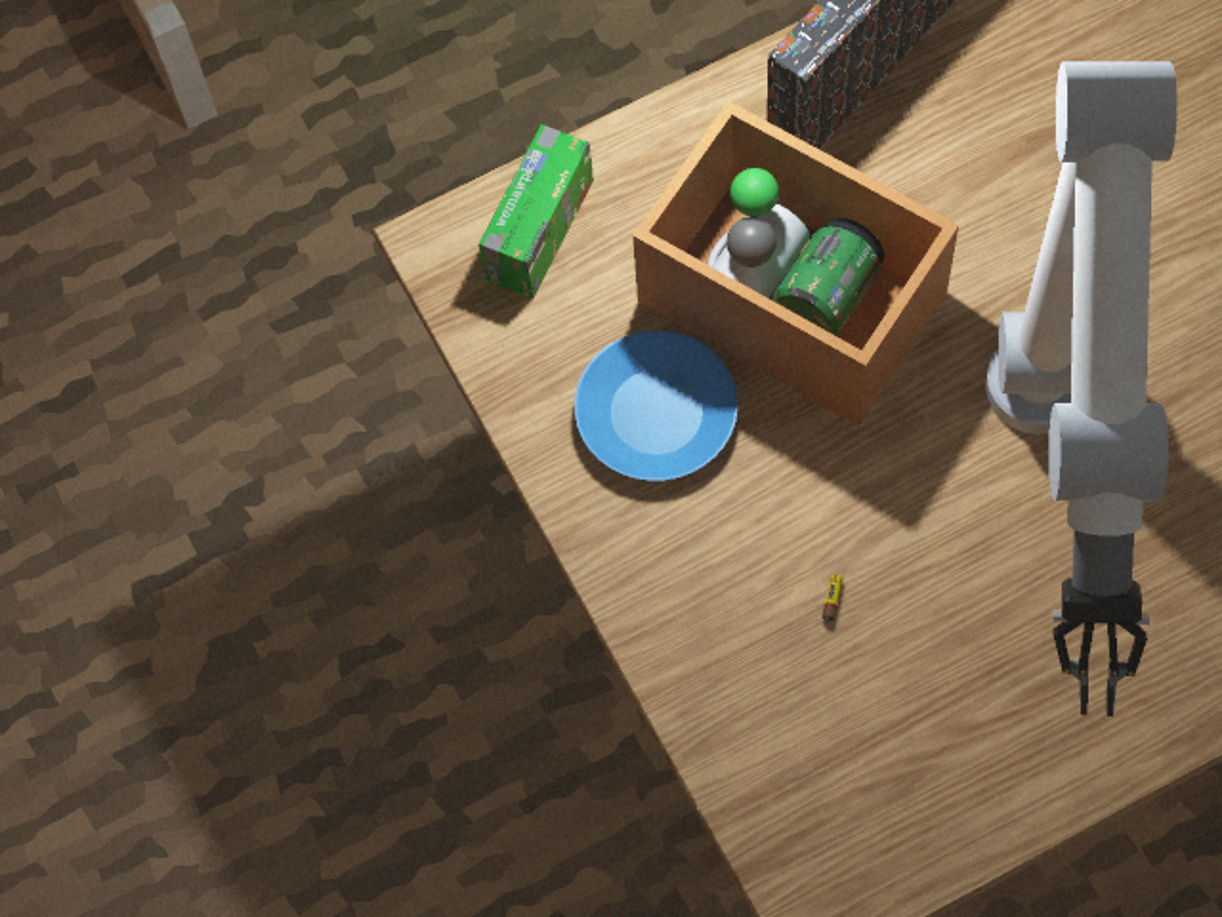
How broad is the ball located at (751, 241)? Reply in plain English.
Around 0.06 m, I'd say.
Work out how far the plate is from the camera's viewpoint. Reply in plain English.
Approximately 3.05 m.
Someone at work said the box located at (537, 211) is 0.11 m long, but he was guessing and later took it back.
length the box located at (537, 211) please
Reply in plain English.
0.19 m or so.
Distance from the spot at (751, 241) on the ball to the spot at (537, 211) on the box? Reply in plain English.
That's roughly 0.26 m.
